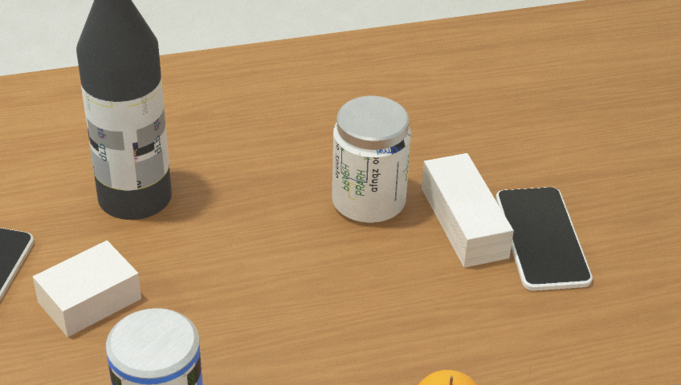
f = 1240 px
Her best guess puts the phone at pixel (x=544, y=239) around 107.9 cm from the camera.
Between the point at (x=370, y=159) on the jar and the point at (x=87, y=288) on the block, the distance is 29.3 cm.
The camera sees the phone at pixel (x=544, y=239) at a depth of 123.1 cm.
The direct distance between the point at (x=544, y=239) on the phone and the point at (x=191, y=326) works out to 40.3 cm.
